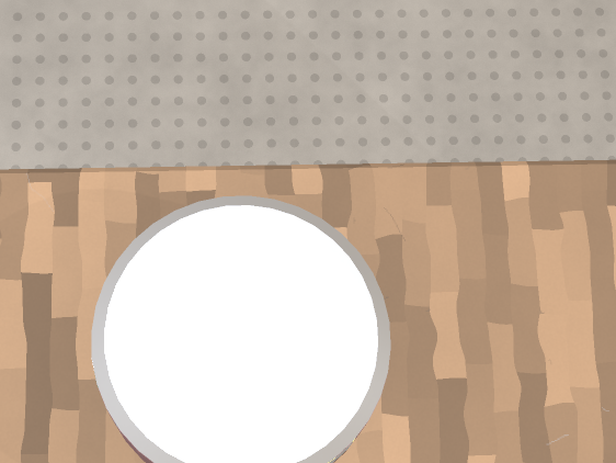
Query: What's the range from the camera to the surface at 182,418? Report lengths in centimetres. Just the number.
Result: 40.7
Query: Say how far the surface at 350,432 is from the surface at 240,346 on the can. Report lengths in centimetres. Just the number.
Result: 3.9
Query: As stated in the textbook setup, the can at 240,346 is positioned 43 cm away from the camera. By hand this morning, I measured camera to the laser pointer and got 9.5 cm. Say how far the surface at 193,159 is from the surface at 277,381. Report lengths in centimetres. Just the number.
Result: 96
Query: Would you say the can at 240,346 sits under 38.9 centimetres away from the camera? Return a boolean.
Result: false
